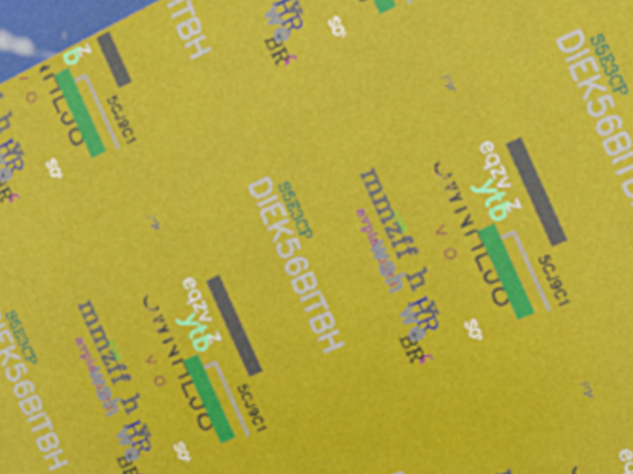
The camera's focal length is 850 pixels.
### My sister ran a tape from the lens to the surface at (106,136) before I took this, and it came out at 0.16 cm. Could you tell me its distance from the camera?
It looks closer to 14.4 cm, so I'd double-check that 0.16 cm.

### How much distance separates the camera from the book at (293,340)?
14.1 cm

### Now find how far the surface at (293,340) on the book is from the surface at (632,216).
5.7 cm

